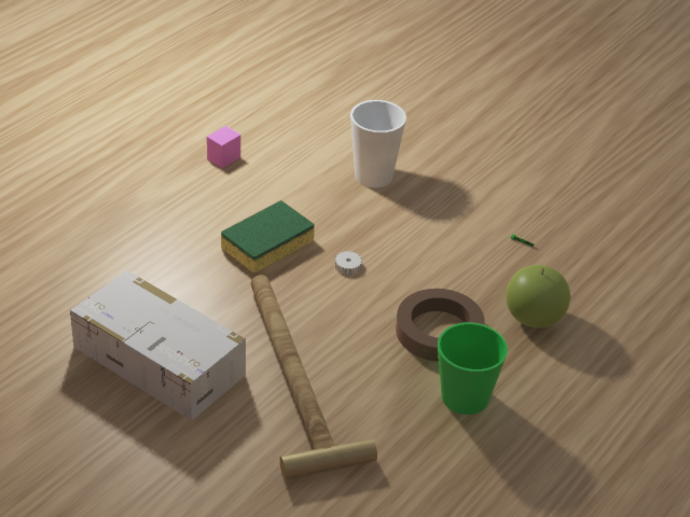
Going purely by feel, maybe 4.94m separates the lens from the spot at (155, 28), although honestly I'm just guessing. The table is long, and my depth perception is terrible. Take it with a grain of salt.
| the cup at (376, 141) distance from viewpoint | 2.05m |
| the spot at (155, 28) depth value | 2.42m |
